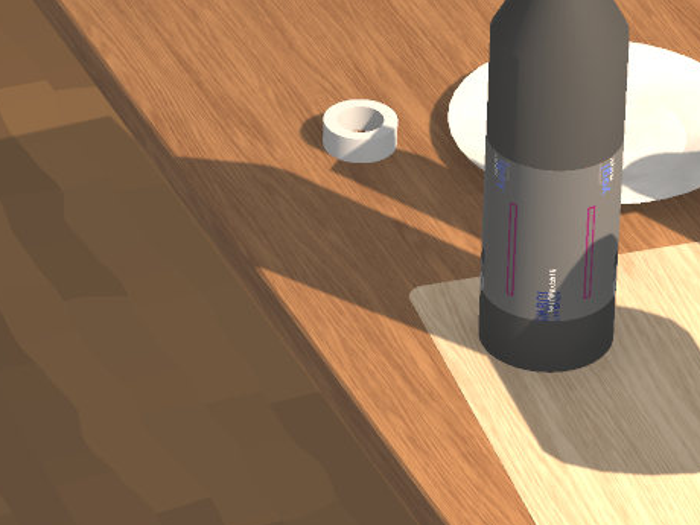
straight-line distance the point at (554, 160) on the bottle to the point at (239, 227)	30 centimetres
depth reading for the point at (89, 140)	567 centimetres
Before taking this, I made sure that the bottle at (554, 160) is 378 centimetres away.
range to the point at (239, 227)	399 centimetres
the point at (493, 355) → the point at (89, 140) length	152 centimetres
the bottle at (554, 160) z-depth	378 centimetres
